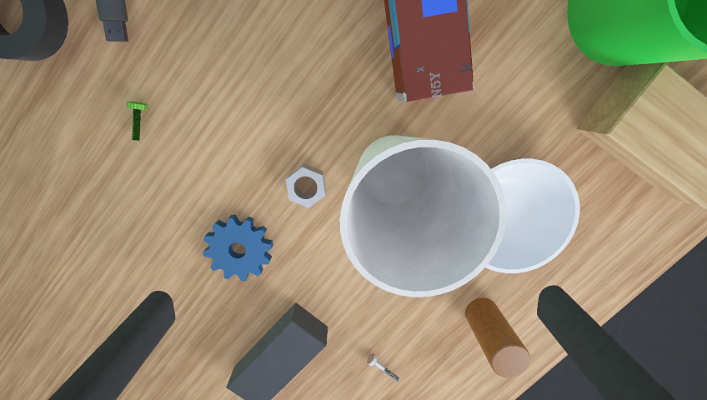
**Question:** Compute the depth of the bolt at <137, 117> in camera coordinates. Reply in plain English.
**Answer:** The depth of the bolt at <137, 117> is 0.255 m.

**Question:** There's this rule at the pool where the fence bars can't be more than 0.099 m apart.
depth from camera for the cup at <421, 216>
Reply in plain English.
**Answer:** The camera sees the cup at <421, 216> at a depth of 0.247 m.

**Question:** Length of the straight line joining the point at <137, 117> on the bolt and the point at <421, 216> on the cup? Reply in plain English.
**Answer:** The distance from the point at <137, 117> on the bolt to the point at <421, 216> on the cup is 0.201 m.

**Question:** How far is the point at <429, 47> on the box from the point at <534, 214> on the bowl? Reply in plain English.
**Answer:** The direct distance between the point at <429, 47> on the box and the point at <534, 214> on the bowl works out to 0.15 m.

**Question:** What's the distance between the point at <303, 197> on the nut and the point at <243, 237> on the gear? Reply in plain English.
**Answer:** The direct distance between the point at <303, 197> on the nut and the point at <243, 237> on the gear works out to 0.055 m.

